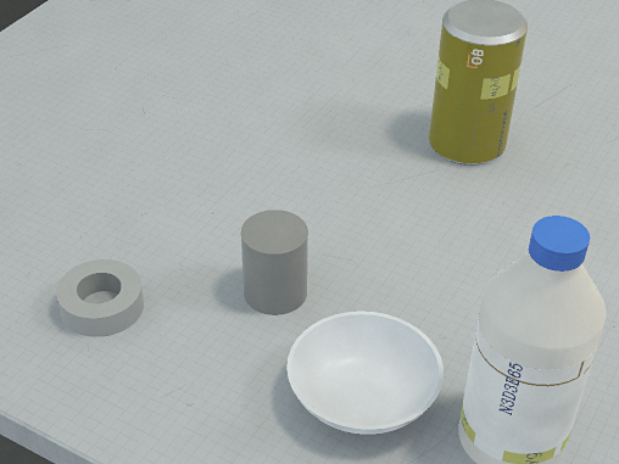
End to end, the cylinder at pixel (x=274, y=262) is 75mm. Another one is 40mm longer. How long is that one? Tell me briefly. That comes to 115mm.
